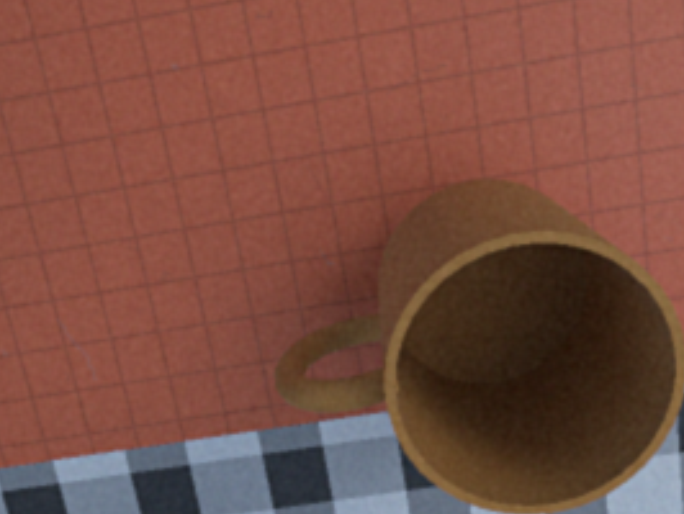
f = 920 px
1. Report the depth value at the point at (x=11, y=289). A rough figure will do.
36 centimetres, roughly.
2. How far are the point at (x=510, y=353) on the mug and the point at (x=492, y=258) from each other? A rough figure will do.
4 centimetres or so.
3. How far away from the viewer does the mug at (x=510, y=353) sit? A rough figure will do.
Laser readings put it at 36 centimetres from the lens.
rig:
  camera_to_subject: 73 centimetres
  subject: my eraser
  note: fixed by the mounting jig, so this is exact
The answer is 36 centimetres.
